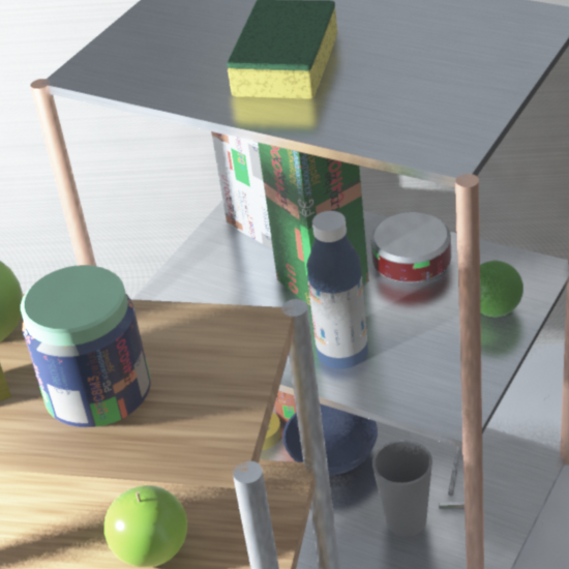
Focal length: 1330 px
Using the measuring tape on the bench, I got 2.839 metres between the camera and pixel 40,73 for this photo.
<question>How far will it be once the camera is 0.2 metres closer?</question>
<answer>It works out to 2.639 metres.</answer>
